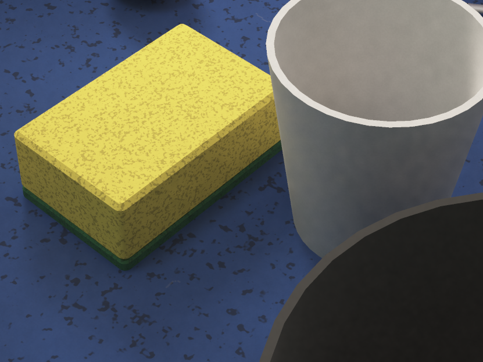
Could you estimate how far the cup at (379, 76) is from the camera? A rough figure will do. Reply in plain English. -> The camera sees the cup at (379, 76) at a depth of 21 in.
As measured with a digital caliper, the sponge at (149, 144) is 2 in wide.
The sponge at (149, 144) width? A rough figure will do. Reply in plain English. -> The span of the sponge at (149, 144) from edge to edge is 2 in.
